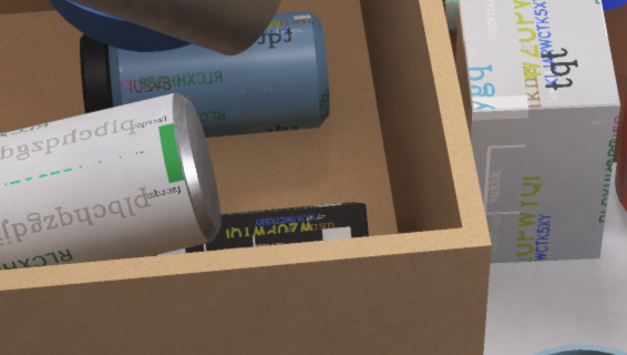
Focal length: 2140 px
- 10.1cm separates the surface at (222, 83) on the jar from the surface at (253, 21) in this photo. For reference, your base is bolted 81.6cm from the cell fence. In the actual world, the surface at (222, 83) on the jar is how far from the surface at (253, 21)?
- 10.1cm
